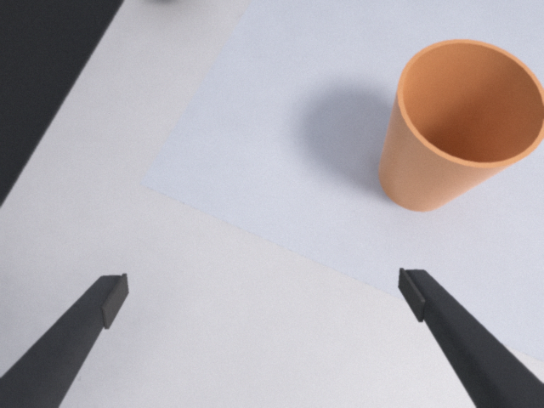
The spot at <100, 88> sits 0.384 meters from the camera.
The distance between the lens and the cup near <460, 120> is 0.33 meters.
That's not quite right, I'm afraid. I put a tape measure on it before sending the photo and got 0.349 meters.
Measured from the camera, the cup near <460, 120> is 0.349 meters away.
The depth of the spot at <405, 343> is 0.332 meters.
